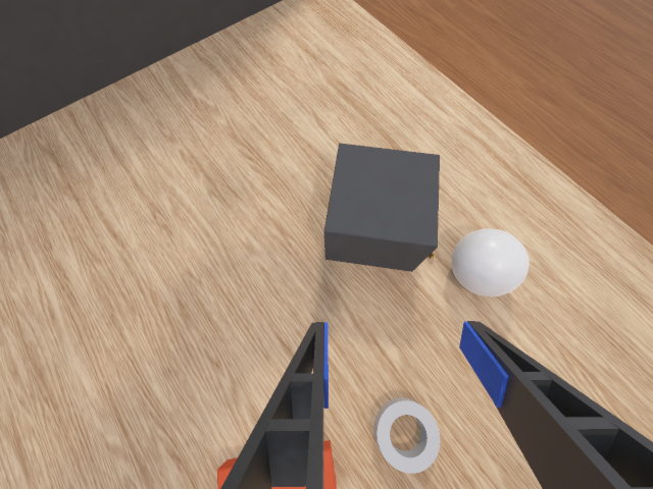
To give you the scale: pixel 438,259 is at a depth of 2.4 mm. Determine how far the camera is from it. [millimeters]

2.4 mm can't be right. It looks like about 328 mm.

